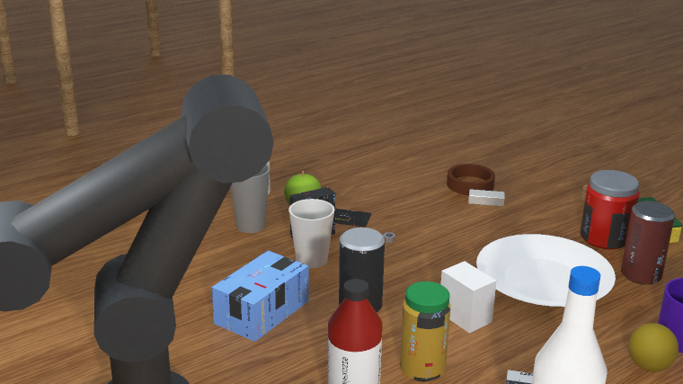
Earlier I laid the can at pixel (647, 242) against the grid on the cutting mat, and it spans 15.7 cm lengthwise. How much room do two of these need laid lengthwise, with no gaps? 31.4 cm
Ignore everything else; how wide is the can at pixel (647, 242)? approx. 7.5 cm
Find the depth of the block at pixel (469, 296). approx. 152.9 cm
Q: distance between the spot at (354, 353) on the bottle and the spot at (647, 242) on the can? approx. 66.5 cm
